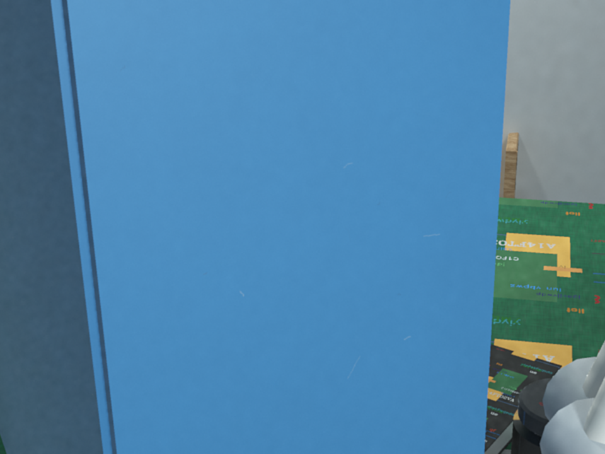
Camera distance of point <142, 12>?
13.6 inches
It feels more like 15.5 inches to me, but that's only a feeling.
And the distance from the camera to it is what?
13.6 inches
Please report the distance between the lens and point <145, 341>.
15.4 inches
